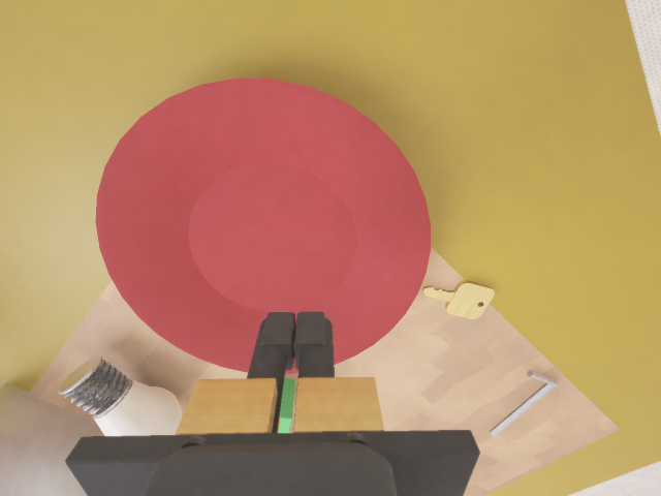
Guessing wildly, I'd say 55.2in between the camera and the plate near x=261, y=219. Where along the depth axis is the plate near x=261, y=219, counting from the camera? 6.3in
